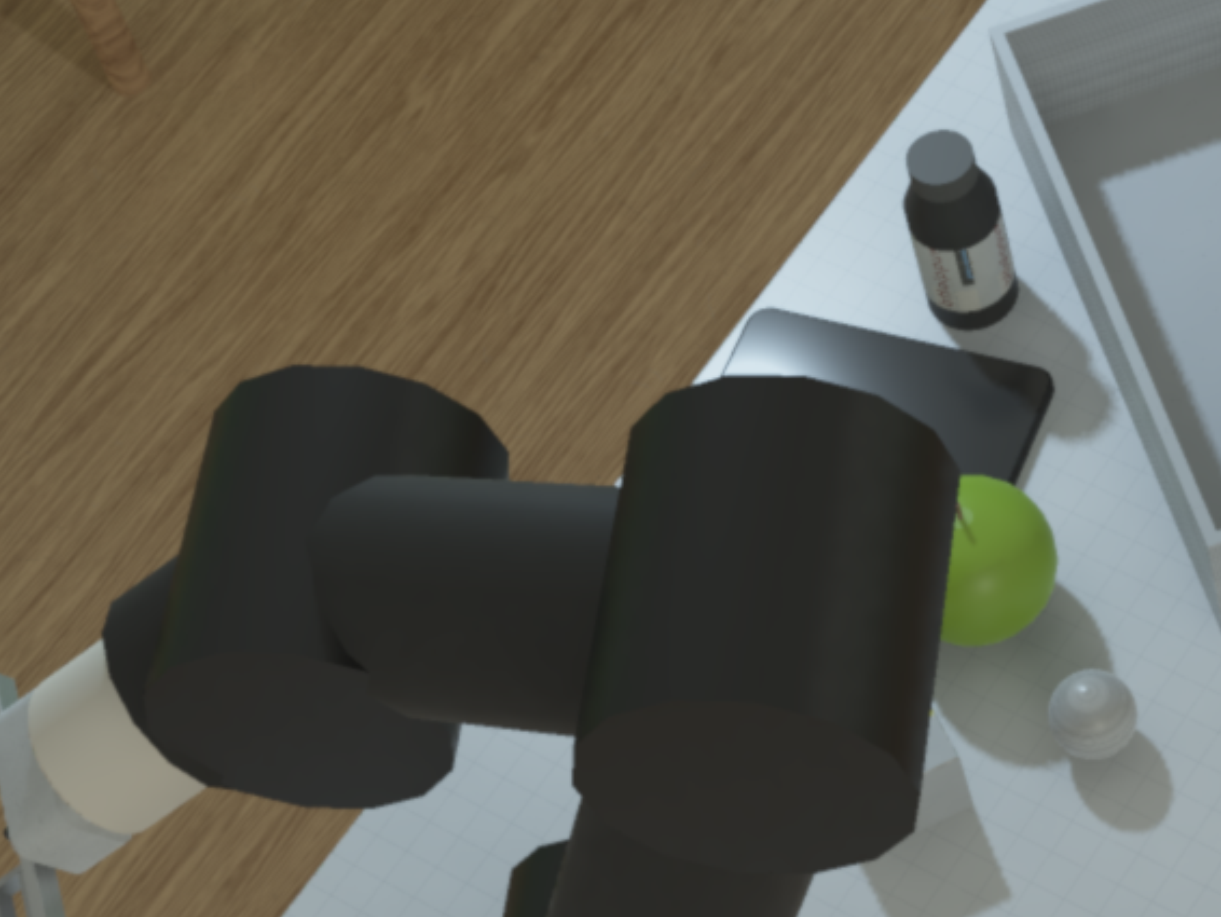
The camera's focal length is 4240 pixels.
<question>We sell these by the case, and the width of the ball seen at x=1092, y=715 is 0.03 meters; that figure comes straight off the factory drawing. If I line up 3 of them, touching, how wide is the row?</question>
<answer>Going by the figure you gave, it's 0.09 meters.</answer>
